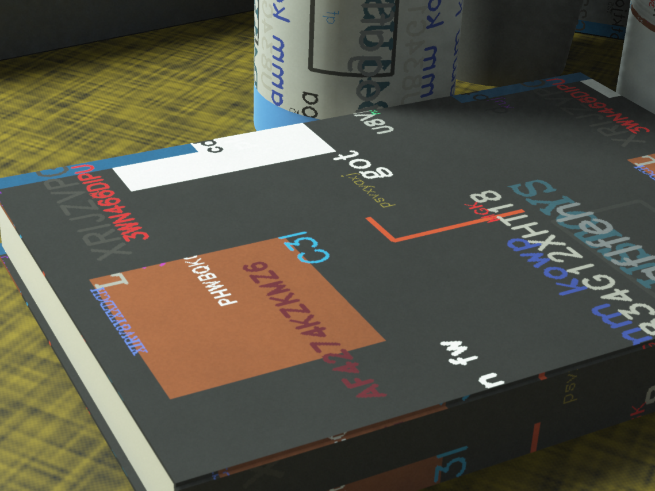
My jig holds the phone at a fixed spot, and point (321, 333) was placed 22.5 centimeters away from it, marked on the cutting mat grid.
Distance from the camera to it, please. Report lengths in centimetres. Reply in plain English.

It's 22.5 centimeters away.

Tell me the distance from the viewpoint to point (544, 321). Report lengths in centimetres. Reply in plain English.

That's 23.1 centimeters.

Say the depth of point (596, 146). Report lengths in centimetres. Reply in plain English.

29.8 centimeters from the camera.

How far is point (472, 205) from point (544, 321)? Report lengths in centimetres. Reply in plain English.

It comes to 4.5 centimeters.

